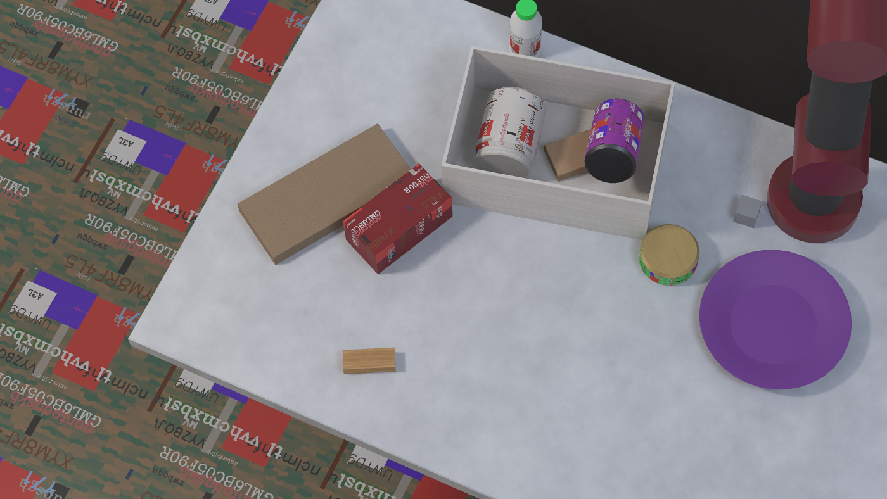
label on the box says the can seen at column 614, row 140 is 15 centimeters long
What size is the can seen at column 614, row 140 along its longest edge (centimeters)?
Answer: It's 15 cm.
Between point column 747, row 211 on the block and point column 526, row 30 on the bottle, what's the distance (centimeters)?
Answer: 51 cm
